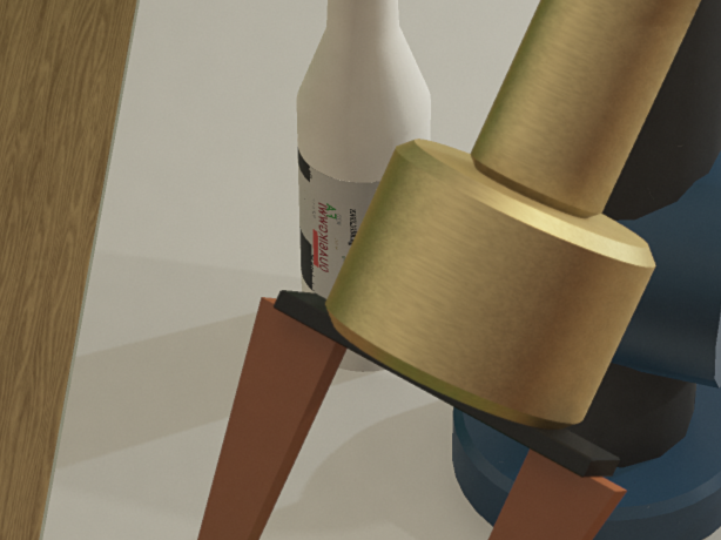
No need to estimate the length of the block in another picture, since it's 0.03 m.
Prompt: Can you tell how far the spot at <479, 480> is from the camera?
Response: 1.32 m.

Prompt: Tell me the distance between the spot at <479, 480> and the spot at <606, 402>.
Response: 0.07 m.

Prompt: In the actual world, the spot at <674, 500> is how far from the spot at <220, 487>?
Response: 0.45 m.

